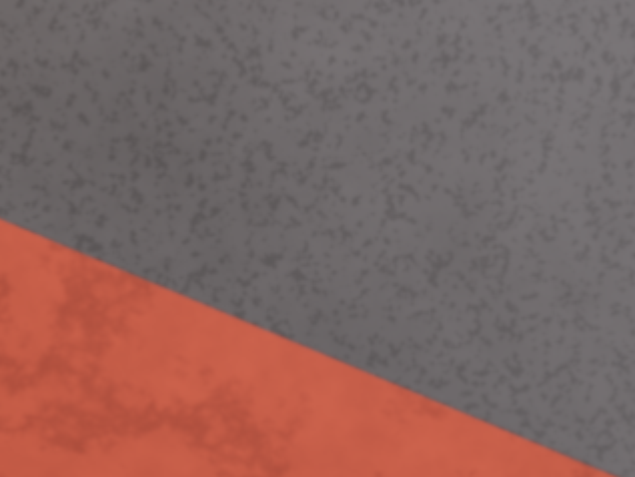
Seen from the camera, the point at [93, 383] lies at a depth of 56.5 in.
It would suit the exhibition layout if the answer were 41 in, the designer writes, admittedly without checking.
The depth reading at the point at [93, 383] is 56.5 in.
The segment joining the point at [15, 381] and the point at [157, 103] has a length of 43.2 in.
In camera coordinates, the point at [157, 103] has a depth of 15.9 in.
